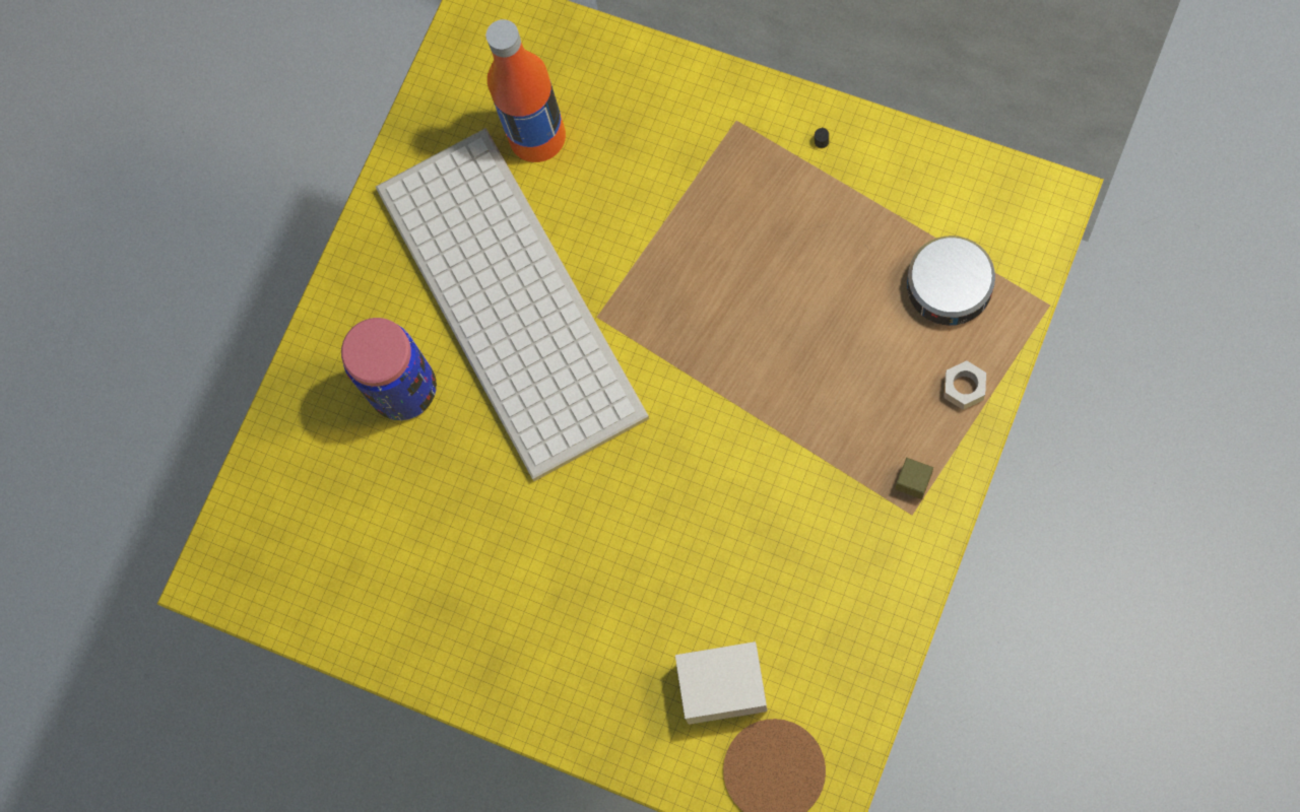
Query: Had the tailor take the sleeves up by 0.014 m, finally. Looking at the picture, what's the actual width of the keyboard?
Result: 0.13 m.
